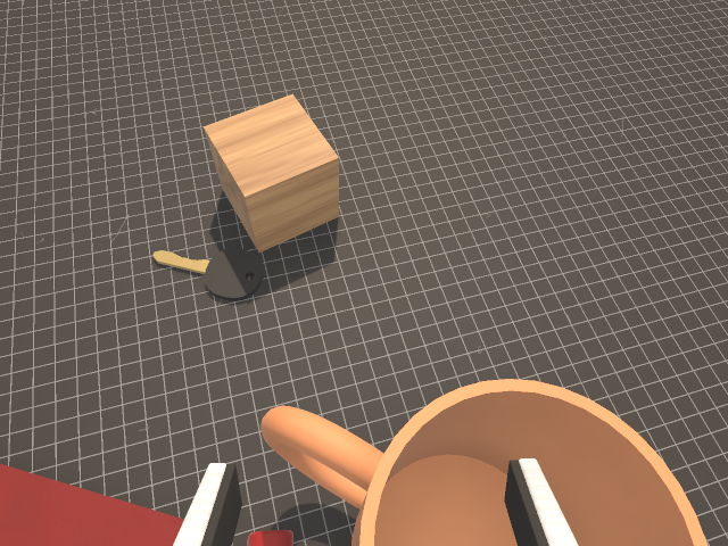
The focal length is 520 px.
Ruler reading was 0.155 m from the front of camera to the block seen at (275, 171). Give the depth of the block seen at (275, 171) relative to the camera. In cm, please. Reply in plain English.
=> That's 15.5 centimeters.
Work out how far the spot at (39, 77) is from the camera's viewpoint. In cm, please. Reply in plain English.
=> 21.3 centimeters.
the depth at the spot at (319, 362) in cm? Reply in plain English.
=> Depth: 15.9 centimeters.
